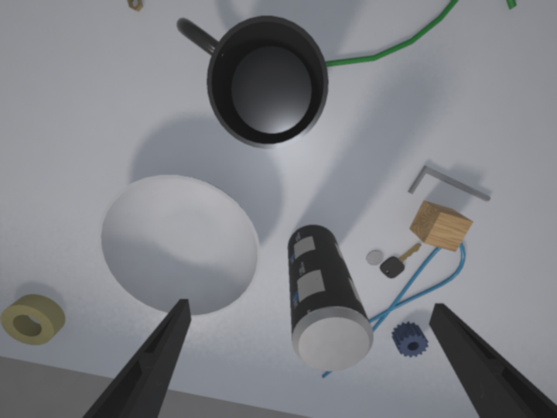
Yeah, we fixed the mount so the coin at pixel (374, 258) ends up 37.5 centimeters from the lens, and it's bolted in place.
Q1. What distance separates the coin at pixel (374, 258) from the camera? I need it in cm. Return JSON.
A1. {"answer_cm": 37.5}

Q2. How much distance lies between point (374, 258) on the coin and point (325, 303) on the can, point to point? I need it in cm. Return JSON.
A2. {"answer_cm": 18.4}

